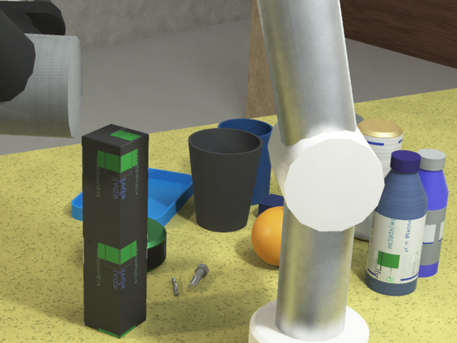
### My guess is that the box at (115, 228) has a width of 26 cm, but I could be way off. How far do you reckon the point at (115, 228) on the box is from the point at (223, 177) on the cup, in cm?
approximately 24.6 cm

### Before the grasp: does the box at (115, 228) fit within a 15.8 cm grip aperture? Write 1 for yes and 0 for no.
1

